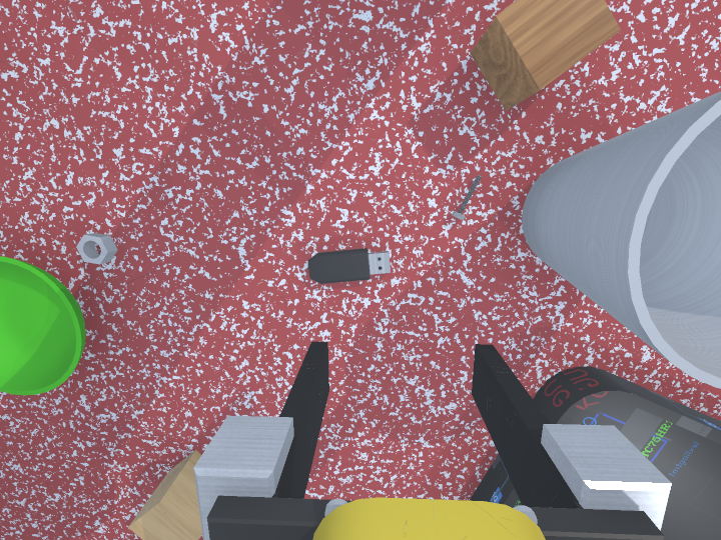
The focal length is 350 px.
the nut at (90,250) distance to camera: 21 cm
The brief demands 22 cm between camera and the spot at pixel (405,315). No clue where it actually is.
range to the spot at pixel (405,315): 21 cm
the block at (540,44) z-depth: 14 cm
